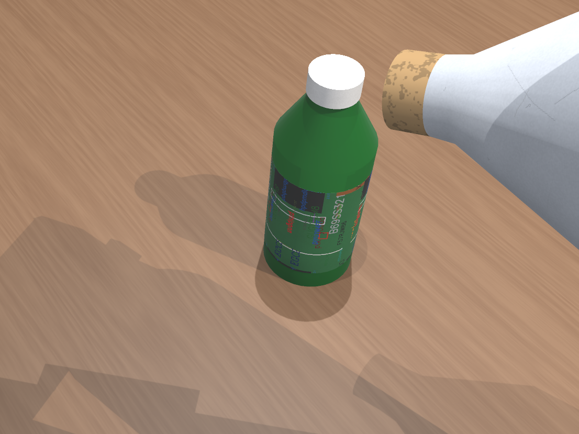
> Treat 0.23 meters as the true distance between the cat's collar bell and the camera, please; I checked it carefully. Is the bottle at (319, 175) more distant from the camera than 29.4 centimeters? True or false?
true
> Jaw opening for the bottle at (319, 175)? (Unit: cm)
5.8 centimeters
